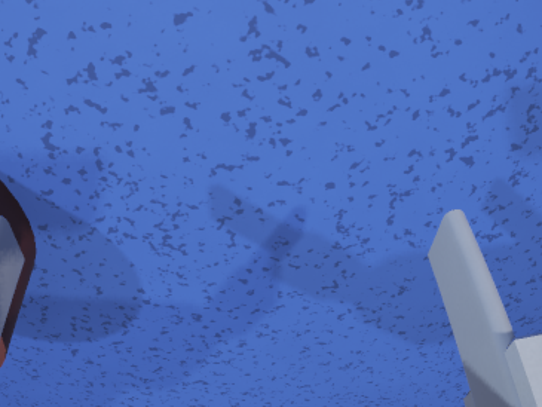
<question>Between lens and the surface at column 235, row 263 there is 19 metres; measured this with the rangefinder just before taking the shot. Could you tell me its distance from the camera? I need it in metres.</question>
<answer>That 19 metres doesn't fit this picture. I'd estimate 0.203 metres.</answer>
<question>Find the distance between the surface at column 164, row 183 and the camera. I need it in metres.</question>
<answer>0.17 metres.</answer>
